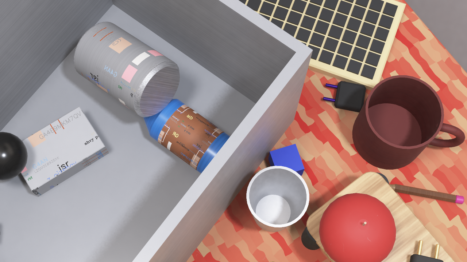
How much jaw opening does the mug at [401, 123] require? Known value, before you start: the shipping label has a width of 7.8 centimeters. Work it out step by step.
Distance from the camera ~ 86.7 cm
Edges: (352, 139), (442, 104)
Apparent size = sqrt((442 - 352)**2 + (139 - 104)**2) = 97 px
Focal length ~ 720 px
Physical size = distance from the camera * apparent size / focal length = 86.7 * 97 / 720 = 11.7 cm
